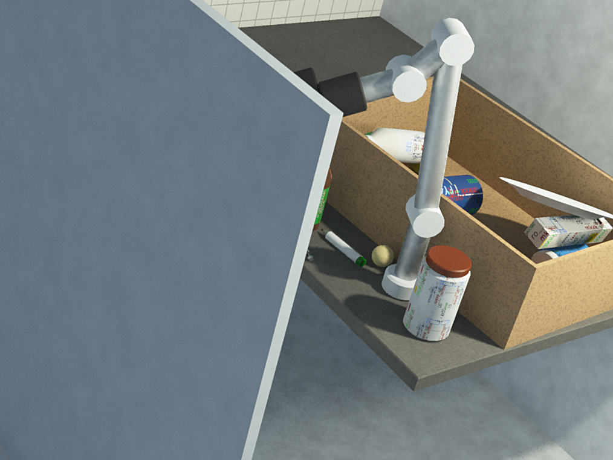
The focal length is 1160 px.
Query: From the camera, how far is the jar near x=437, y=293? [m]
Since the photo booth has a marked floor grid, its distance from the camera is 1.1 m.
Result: 1.1 m
